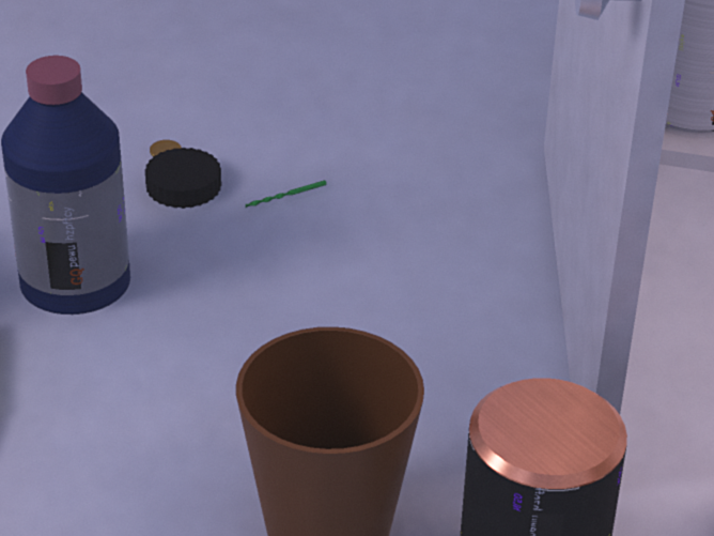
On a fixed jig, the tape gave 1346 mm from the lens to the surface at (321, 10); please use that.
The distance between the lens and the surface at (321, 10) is 1346 mm.
